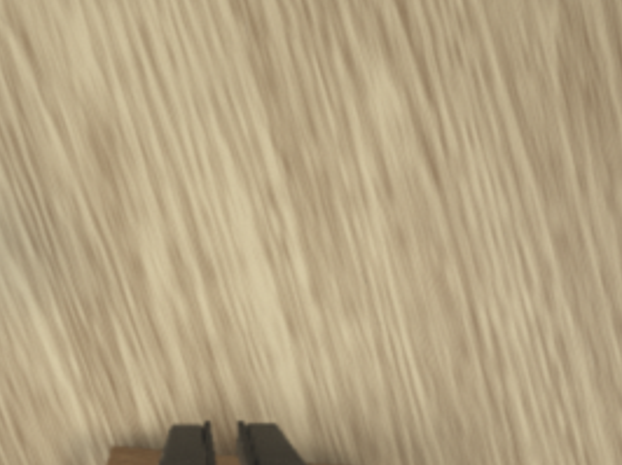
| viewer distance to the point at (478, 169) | 193mm |
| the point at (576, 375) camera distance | 210mm |
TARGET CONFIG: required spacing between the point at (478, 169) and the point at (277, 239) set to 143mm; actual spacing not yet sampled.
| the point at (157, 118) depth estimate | 170mm |
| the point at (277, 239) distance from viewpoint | 183mm |
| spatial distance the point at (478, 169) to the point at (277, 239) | 66mm |
